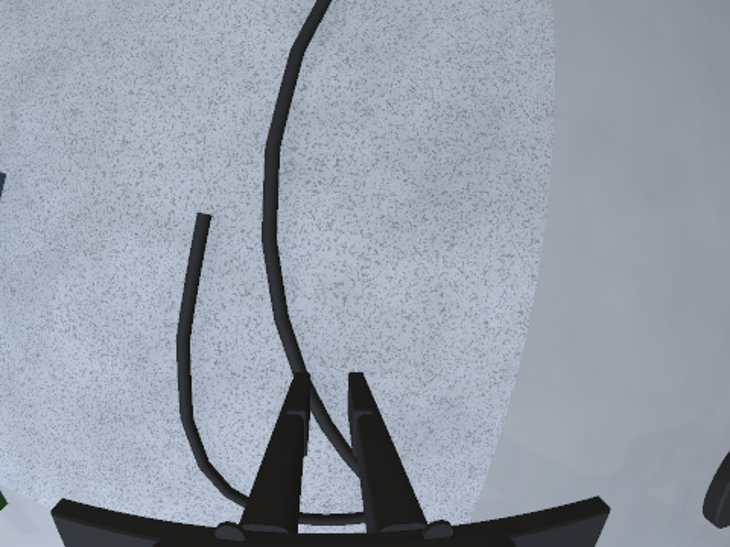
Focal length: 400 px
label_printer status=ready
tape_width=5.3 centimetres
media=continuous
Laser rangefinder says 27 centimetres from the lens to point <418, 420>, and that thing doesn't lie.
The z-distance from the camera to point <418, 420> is 27 centimetres.
